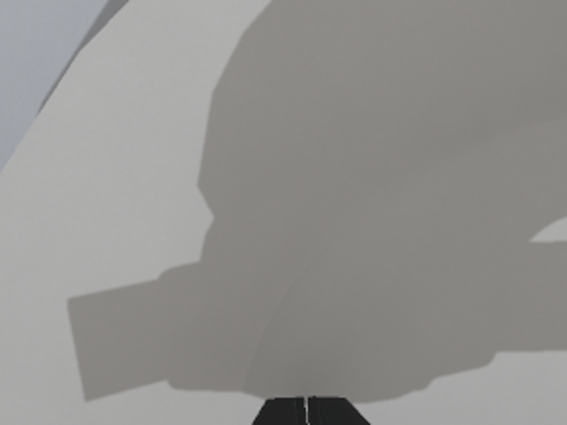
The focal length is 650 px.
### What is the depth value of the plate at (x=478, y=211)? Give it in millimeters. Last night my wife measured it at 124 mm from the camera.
124

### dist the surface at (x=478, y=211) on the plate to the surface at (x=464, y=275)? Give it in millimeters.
14

